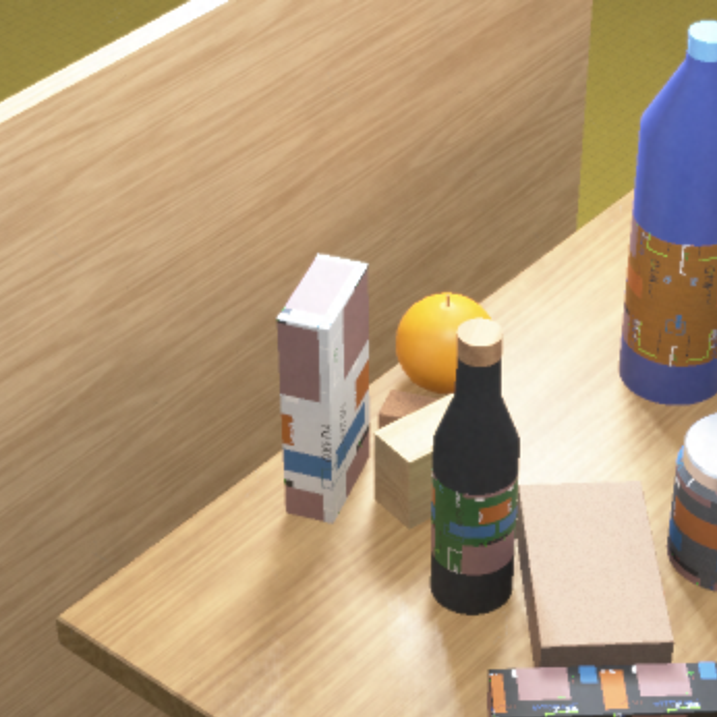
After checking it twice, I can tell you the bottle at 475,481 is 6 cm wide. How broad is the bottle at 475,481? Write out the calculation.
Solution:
Actual span = 6.0 cm (given)
There's nothing to calculate: the width is 6.0 cm.
